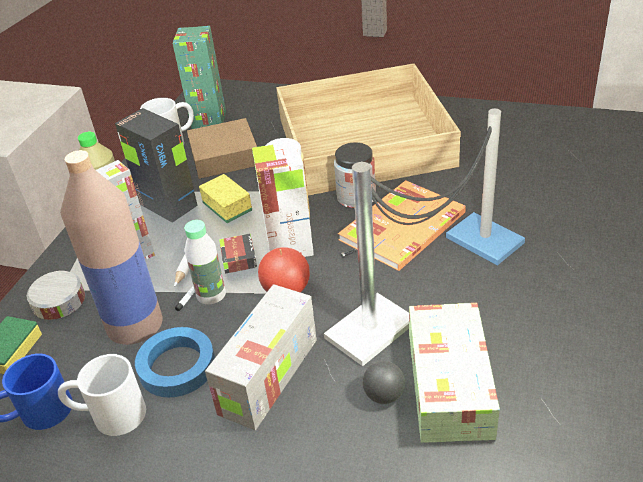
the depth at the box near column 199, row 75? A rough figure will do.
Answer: 60 inches
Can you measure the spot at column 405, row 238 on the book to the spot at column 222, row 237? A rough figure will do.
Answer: 13 inches
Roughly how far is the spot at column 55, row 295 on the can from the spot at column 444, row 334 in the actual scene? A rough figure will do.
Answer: 24 inches
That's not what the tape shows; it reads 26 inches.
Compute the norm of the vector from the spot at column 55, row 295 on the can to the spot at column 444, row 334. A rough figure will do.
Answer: 26 inches
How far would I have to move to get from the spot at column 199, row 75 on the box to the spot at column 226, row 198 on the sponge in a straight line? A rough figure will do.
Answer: 14 inches
